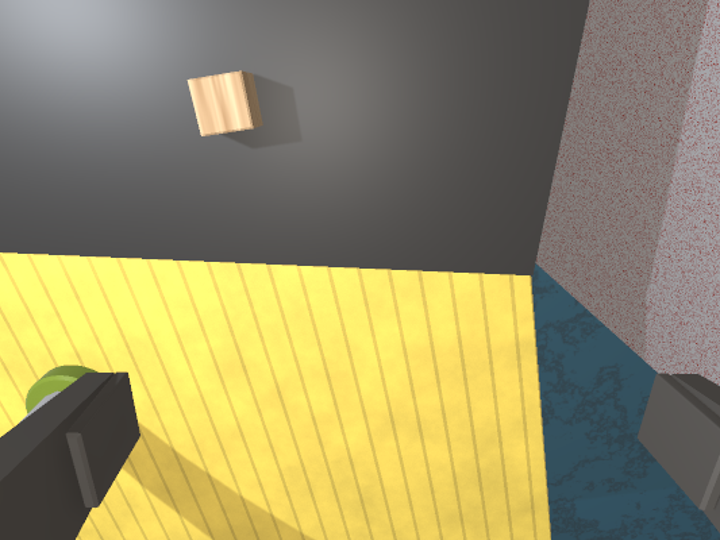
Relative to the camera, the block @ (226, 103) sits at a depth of 30 cm.
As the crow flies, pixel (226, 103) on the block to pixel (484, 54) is 20 cm.
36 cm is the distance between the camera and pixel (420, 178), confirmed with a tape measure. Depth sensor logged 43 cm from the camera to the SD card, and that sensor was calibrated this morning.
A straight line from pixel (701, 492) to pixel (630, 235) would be 79 cm long.
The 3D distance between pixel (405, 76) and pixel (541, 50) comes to 10 cm.
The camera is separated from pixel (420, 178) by 36 cm.
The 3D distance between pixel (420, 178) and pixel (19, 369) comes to 44 cm.
